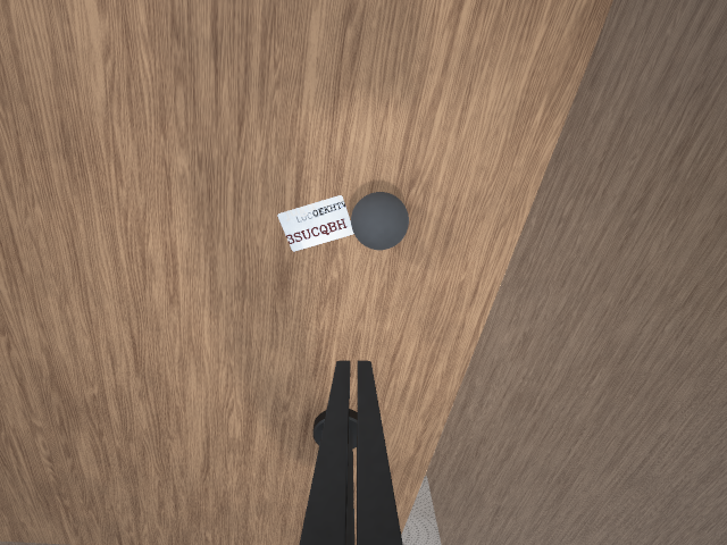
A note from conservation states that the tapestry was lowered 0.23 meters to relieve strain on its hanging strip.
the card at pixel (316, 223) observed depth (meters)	0.455
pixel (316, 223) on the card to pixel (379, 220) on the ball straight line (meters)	0.103
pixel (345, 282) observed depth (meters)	0.496
